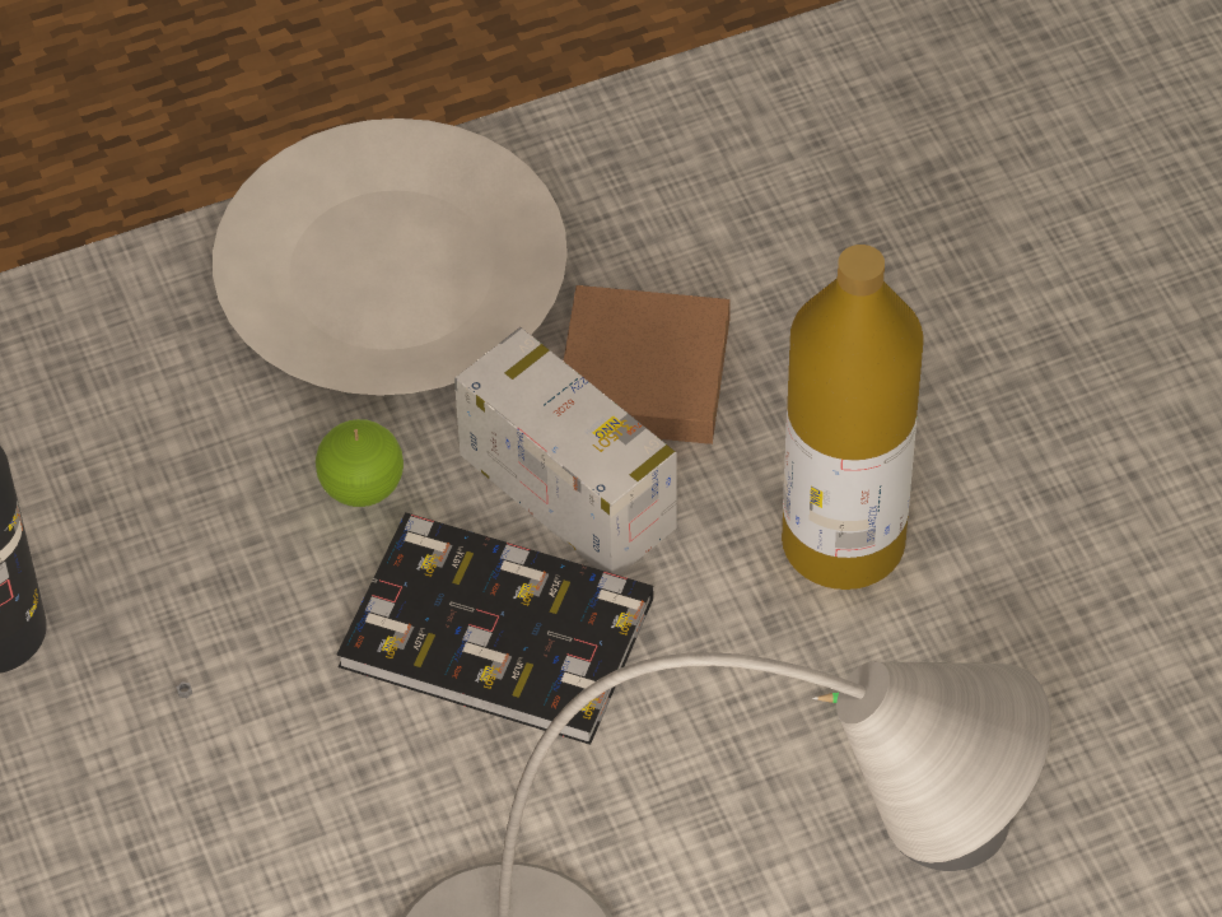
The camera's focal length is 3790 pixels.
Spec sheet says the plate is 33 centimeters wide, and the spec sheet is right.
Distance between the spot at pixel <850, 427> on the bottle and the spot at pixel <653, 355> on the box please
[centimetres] 35
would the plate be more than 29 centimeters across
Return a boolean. True
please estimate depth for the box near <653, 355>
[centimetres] 346
